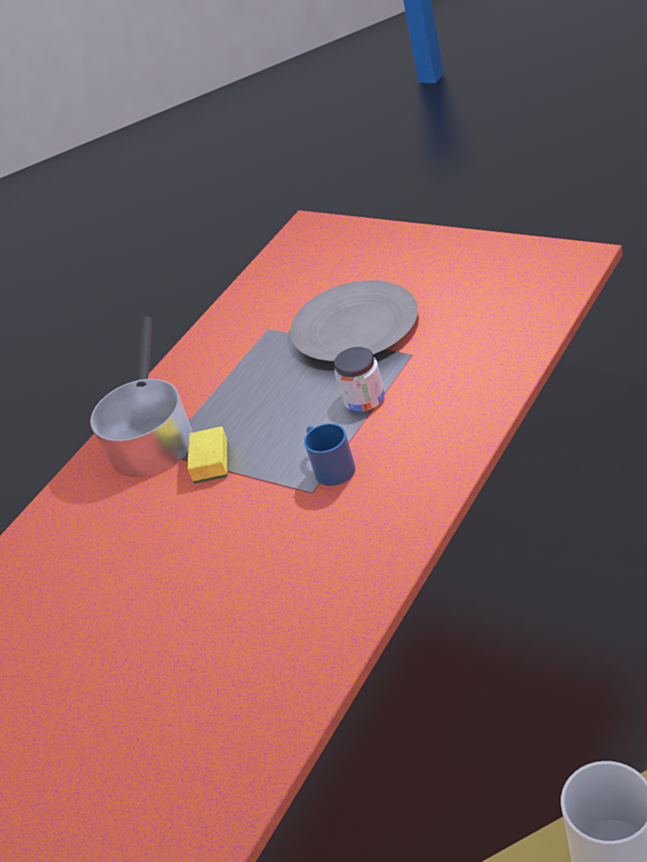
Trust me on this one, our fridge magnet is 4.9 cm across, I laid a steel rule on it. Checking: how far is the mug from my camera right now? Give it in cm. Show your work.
Real size ≈ 7.2 cm
Opposite edges: (309, 459), (350, 447)
Size in the image = √((350 - 309)² + (459 - 447)²) = 43 px
Focal length ≈ 1180 px
Depth = focal length × real size / size in the image = 1180 × 7.2 / 43 = 197.6 cm
